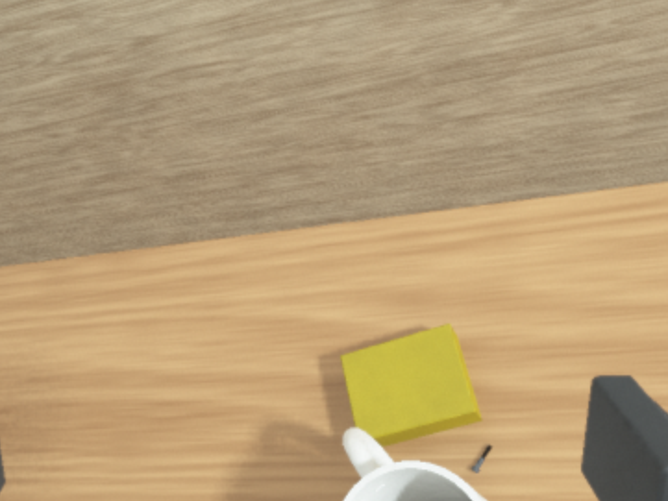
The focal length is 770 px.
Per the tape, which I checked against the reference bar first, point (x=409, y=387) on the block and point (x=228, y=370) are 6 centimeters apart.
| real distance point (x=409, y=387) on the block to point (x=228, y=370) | 6 centimeters. |
